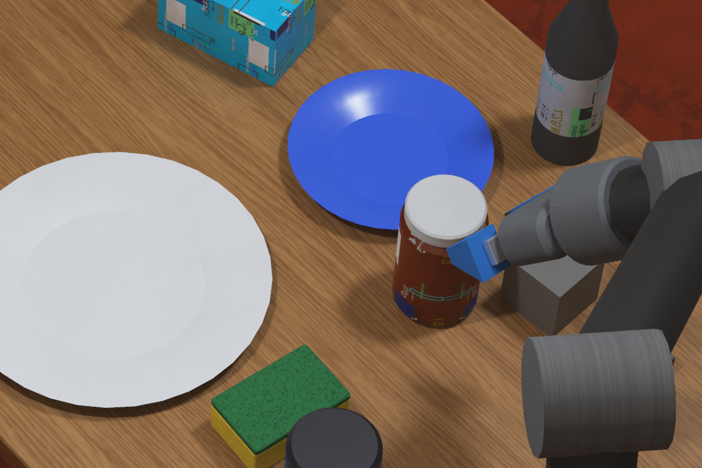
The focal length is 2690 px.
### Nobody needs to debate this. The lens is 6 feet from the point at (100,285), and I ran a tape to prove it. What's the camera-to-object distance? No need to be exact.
6 feet

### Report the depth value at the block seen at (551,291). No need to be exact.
6 feet

